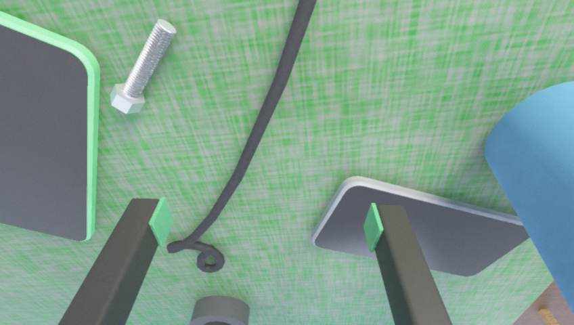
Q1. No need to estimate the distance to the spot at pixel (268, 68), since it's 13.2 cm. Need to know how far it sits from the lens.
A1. 13.2 cm

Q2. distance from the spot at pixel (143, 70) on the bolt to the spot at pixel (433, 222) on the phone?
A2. About 19.6 cm

